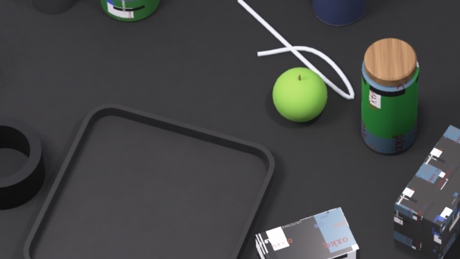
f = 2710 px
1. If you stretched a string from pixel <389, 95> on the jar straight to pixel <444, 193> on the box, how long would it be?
About 0.13 m apart.
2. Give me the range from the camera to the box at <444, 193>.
3.13 m or so.
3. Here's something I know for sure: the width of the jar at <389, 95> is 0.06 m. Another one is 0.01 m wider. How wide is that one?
That comes to 0.07 m.
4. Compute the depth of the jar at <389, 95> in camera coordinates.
2.92 m from the camera.
